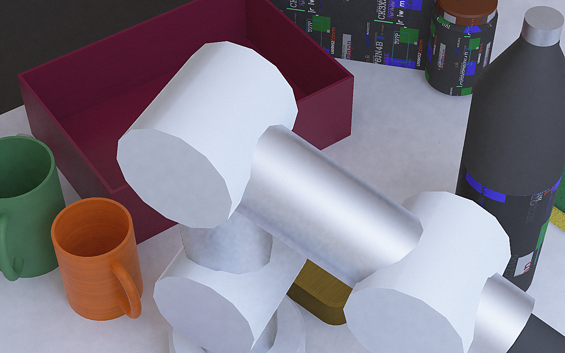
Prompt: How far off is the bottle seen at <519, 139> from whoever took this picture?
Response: Approximately 33 in.

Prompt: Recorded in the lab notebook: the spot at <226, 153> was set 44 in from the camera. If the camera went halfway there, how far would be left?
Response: That would be 22 in.

